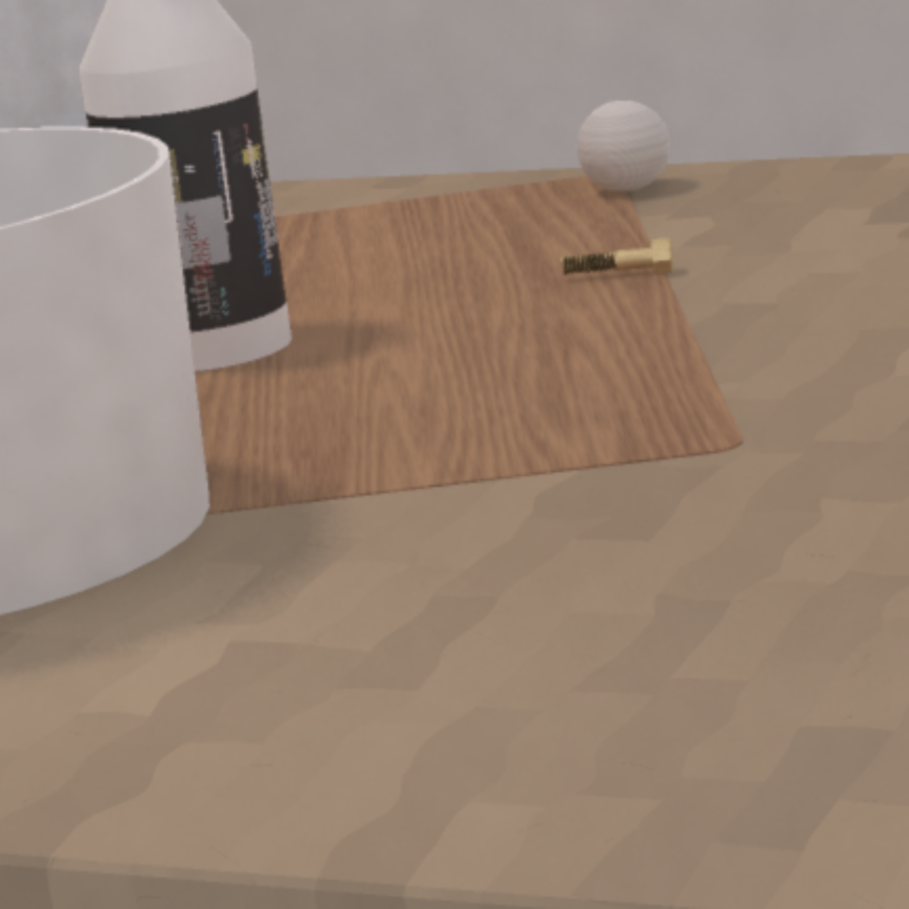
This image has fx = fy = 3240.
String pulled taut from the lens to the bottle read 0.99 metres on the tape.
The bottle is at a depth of 0.99 metres.
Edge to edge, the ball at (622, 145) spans 0.032 metres.
